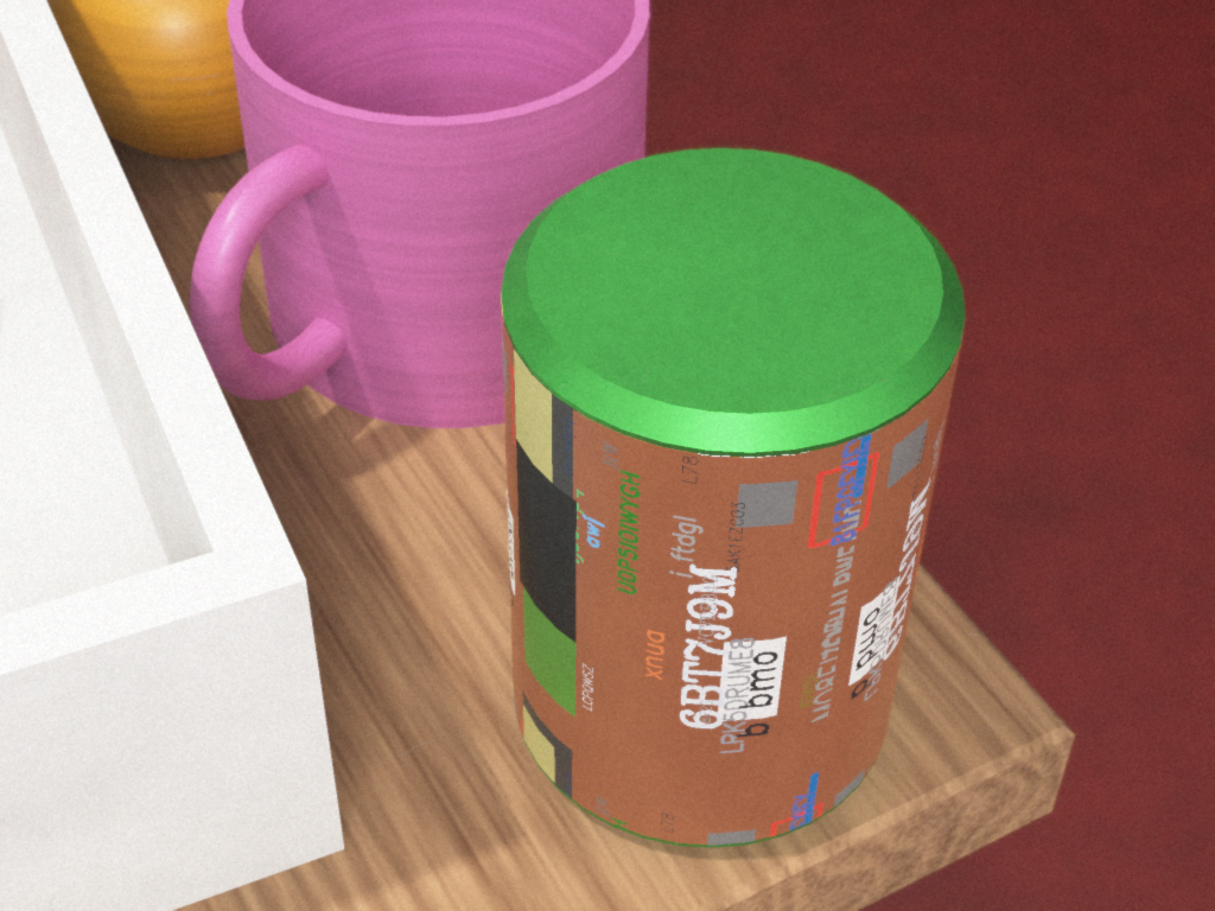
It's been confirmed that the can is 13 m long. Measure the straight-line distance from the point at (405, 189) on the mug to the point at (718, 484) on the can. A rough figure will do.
13 centimetres

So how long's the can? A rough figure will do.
13 m can't be right. It looks like about 13 centimetres.

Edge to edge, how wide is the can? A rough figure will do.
7 centimetres

